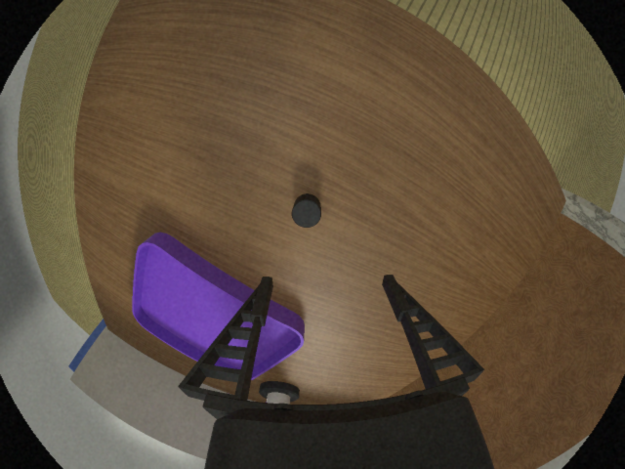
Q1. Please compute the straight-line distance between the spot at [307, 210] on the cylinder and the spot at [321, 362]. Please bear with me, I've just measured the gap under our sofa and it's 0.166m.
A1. approx. 0.285m

